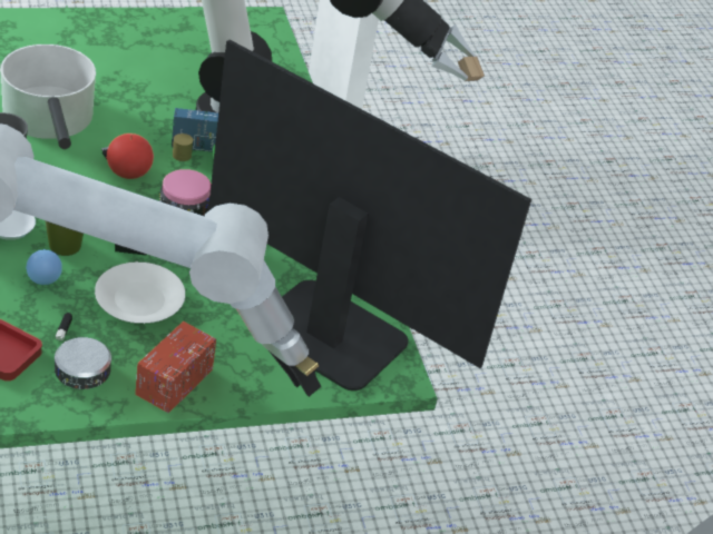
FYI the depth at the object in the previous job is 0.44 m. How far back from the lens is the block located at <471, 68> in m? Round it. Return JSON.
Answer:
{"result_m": 2.5}
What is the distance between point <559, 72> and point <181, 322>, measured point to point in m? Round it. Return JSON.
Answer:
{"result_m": 2.7}
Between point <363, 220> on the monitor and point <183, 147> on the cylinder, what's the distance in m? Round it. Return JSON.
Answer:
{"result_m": 0.6}
